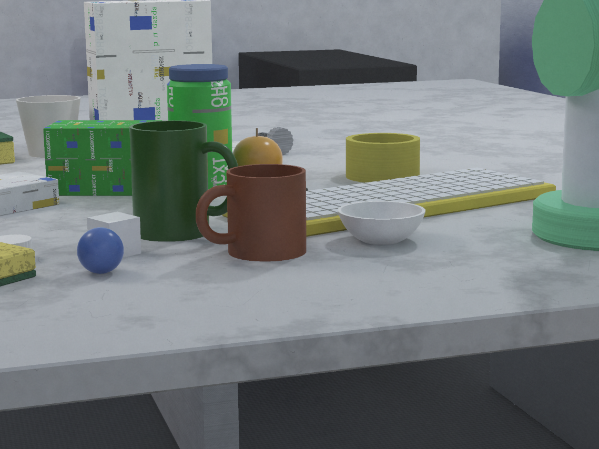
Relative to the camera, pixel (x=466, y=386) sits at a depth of 330 centimetres.
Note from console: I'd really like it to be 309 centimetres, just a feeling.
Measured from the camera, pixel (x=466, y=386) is 330 centimetres away.
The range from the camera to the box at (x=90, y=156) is 131 centimetres.
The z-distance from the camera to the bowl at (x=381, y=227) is 105 centimetres.
